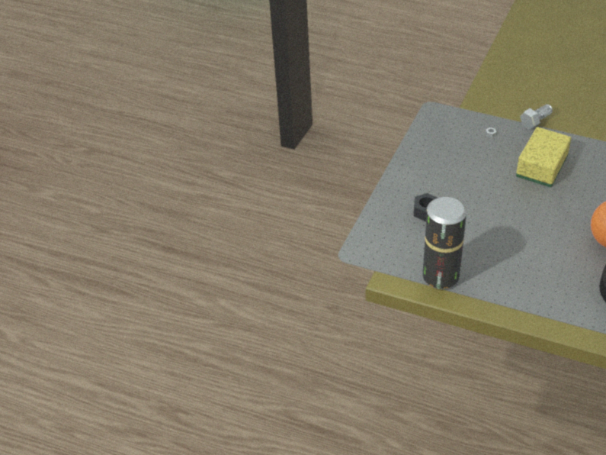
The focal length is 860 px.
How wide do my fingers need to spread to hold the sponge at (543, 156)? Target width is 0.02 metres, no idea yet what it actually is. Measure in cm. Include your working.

Distance ≈ 138.6 cm
Endpoints: (523, 150), (563, 163)
Span in pixels = √((563 − 523)² + (163 − 150)²) = 42 px
Real span = distance × span in pixels ÷ focal length = 138.6 × 42 ÷ 860 = 6.8 cm
